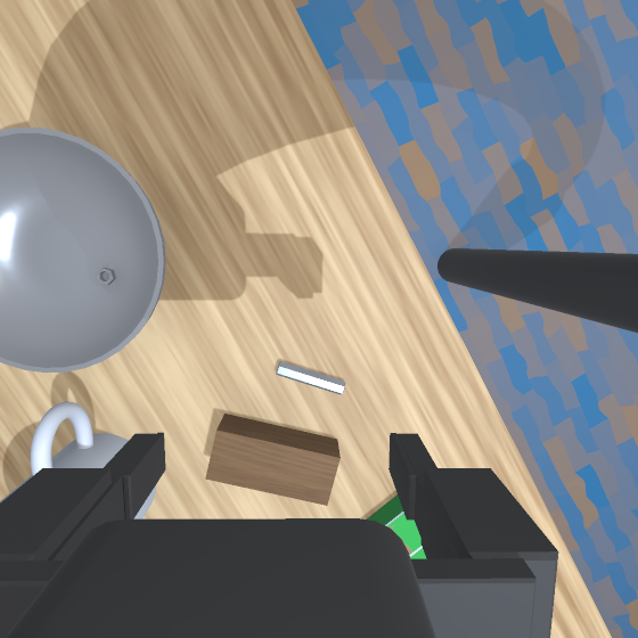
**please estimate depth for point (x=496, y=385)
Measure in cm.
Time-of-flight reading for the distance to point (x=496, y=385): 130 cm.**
It's 130 cm, as stated.

